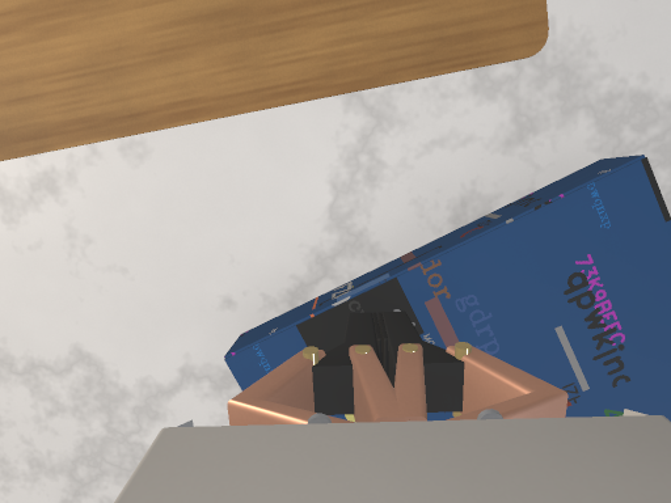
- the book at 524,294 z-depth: 6.1in.
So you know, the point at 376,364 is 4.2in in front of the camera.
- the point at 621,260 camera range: 5.9in.
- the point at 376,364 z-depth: 4.2in.
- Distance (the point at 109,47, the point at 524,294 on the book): 7.9in.
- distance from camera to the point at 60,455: 8.1in.
